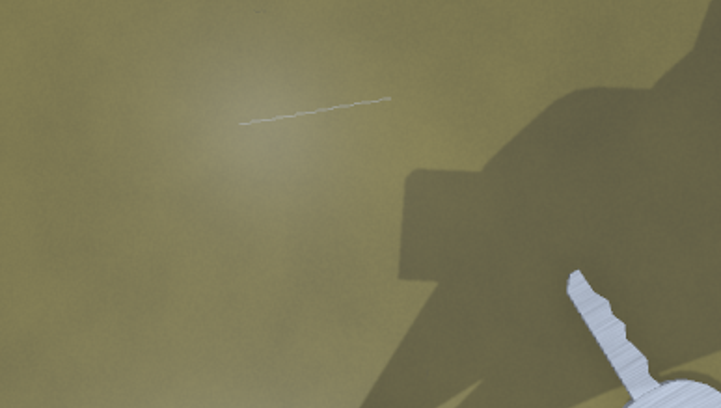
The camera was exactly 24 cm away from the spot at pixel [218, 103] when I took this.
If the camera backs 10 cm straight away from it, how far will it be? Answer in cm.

34

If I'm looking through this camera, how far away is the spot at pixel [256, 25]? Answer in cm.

24

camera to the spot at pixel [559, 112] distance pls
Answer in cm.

23

